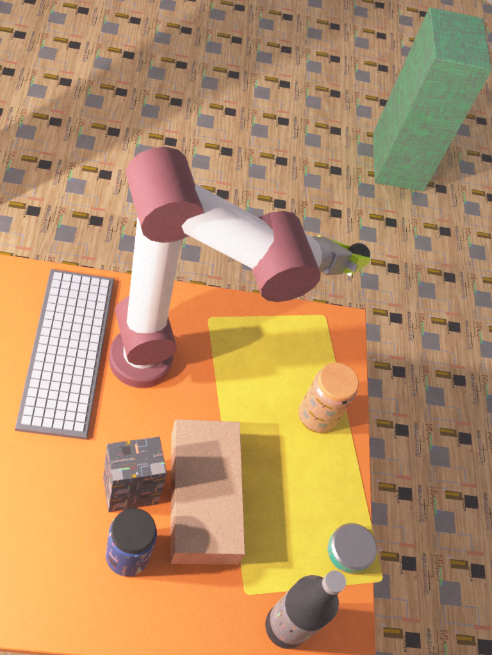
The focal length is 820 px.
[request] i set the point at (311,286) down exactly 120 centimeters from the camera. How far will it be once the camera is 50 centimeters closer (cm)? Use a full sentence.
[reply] Going by the figure you gave, it's 70 centimeters.
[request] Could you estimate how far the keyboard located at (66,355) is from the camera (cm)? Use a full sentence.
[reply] The keyboard located at (66,355) sits 153 centimeters from the camera.
